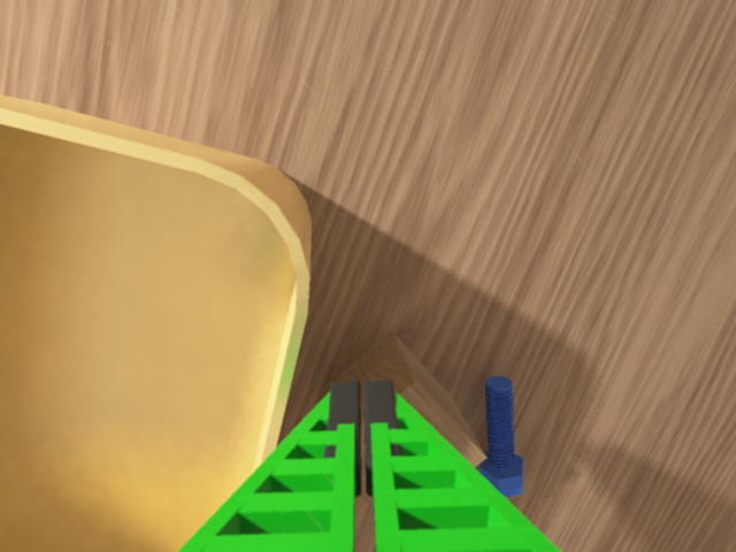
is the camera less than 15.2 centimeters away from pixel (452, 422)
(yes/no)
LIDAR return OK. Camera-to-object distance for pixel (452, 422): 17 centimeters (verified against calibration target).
No
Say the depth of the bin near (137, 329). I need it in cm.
19.1
